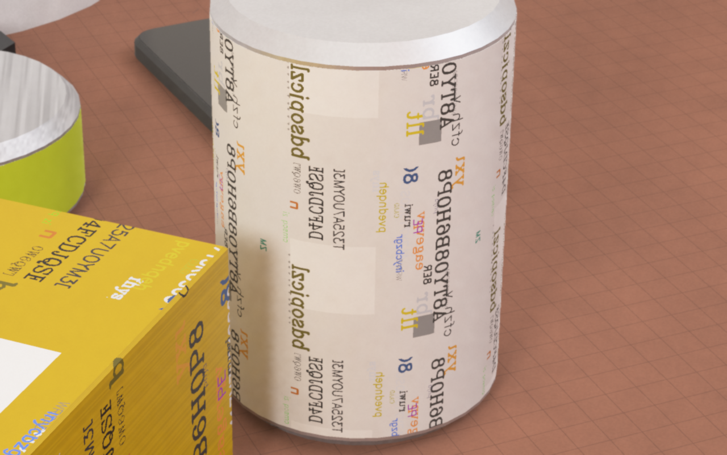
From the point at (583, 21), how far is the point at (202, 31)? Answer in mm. As the crow flies, the point at (583, 21) to the point at (202, 31) is 147 mm.
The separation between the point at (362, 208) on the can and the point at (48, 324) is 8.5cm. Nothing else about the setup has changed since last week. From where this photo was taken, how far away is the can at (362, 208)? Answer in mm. The distance from the camera to the can at (362, 208) is 451 mm.
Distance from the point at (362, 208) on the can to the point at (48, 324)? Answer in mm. Taking depth into account, the point at (362, 208) on the can and the point at (48, 324) are 85 mm apart.
